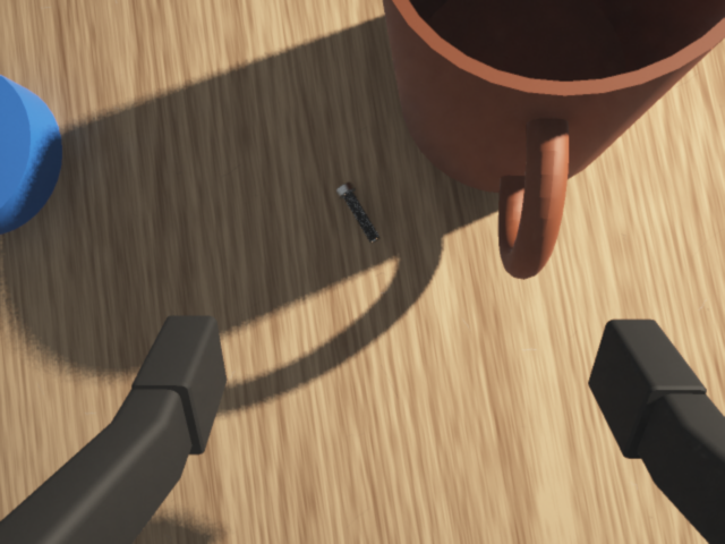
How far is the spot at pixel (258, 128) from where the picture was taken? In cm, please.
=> 22.9 cm
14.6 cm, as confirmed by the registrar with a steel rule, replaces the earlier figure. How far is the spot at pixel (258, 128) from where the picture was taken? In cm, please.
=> 14.6 cm
